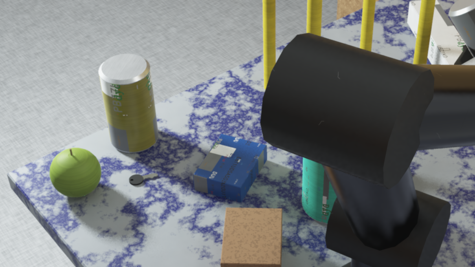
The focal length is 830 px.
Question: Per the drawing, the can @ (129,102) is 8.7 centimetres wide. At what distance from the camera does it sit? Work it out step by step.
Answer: Physical span = 8.7 cm (given)
Edges: (104, 106), (154, 99)
Span in pixels = sqrt((154 - 104)^2 + (106 - 99)^2) = 50 px
Depth = focal length * physical span / span in pixels = 830 * 8.7 / 50 = 144.4 cm
